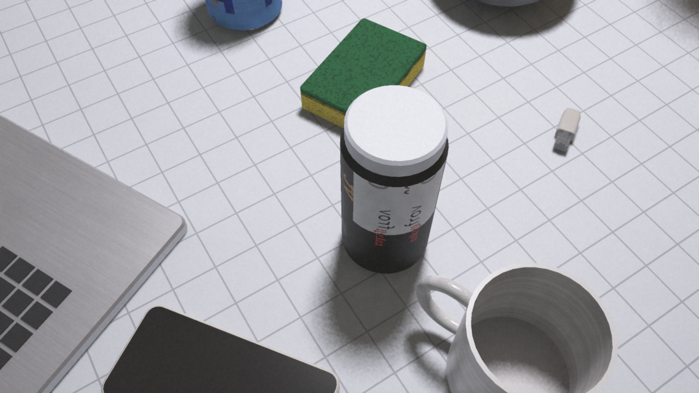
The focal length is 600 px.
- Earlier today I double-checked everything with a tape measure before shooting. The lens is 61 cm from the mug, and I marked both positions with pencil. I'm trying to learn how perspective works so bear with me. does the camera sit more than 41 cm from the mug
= Yes.
